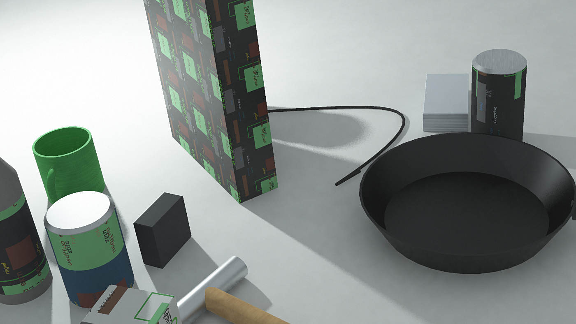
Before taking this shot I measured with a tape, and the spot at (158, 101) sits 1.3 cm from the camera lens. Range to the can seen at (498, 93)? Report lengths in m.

About 0.996 meters.

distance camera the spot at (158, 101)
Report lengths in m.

1.3 cm can't be right. It looks like about 1.273 meters.

